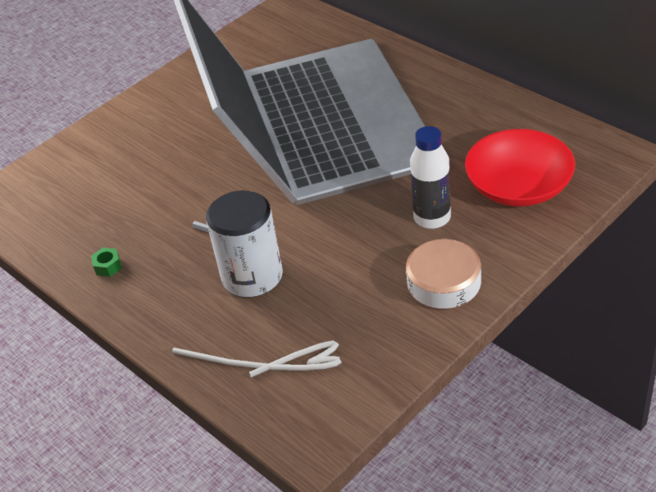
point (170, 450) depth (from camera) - 189.6 cm
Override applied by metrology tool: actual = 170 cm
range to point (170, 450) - 170 cm
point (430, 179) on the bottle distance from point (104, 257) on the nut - 37 cm
